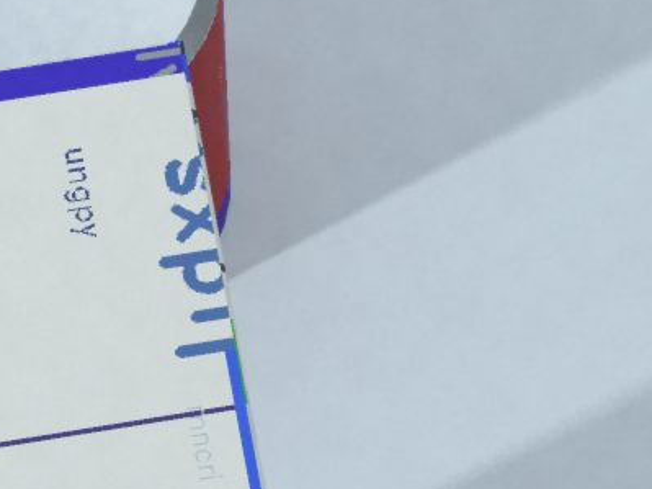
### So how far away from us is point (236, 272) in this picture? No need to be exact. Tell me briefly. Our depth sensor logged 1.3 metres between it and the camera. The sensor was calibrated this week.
1.3 metres from the camera.

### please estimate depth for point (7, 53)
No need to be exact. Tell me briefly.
1.2 metres.

